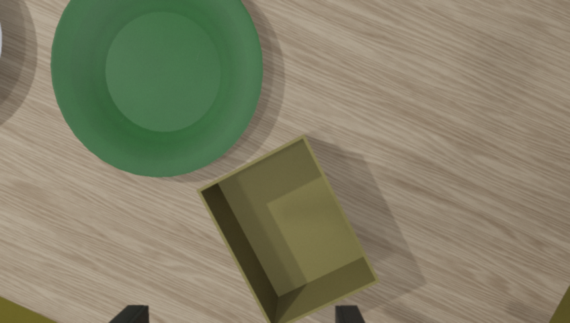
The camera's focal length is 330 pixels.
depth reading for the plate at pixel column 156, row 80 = 0.31 m
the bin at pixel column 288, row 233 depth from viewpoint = 0.316 m
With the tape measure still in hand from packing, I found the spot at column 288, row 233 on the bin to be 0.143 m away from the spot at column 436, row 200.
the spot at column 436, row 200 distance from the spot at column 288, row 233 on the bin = 0.143 m
